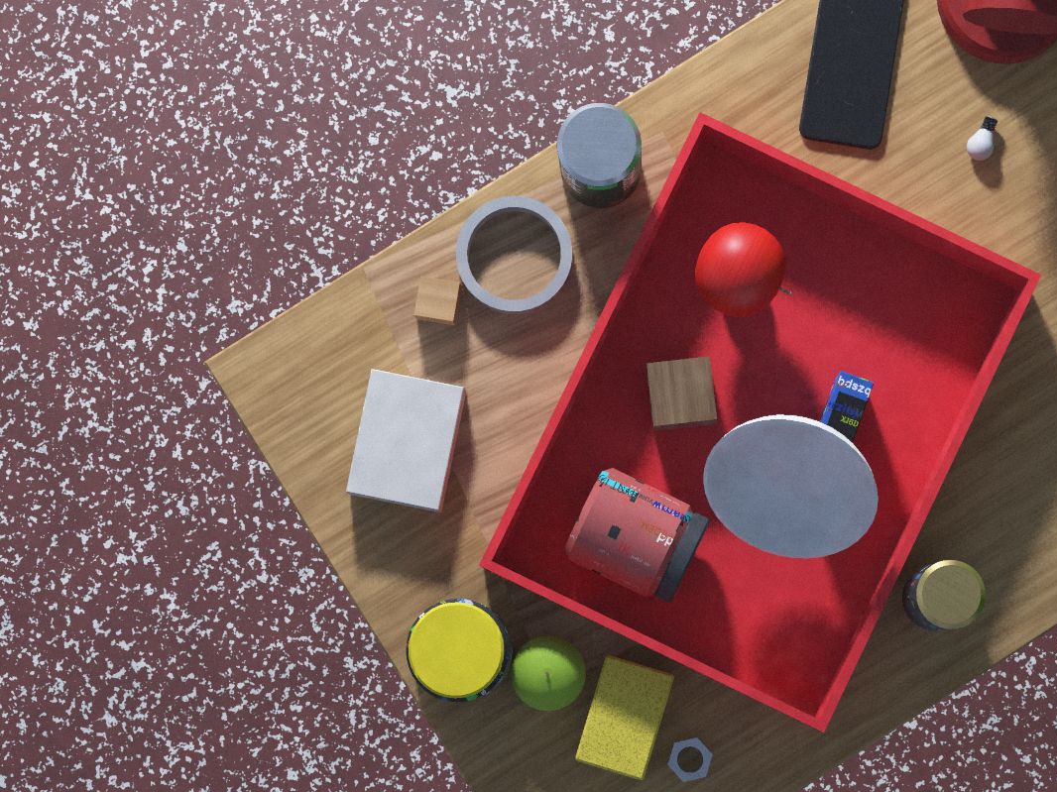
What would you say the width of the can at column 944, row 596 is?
Roughly 0.05 meters.
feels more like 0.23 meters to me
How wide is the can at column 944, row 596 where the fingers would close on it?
It measures about 0.05 meters.
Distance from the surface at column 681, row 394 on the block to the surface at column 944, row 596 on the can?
About 0.27 meters apart.
